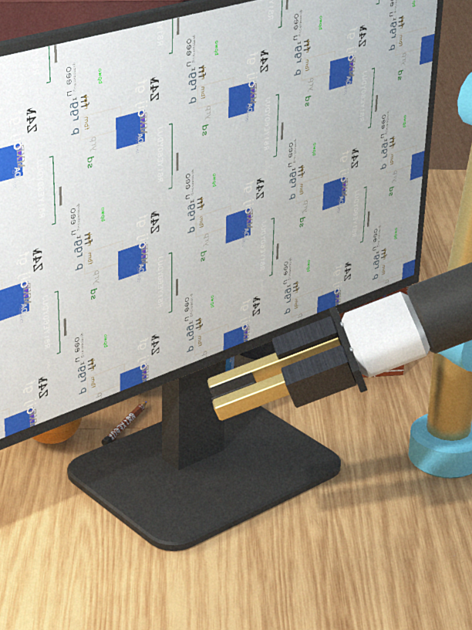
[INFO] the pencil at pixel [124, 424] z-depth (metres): 1.47
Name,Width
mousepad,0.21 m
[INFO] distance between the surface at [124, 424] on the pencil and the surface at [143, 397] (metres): 0.06
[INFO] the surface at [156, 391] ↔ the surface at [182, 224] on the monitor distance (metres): 0.32
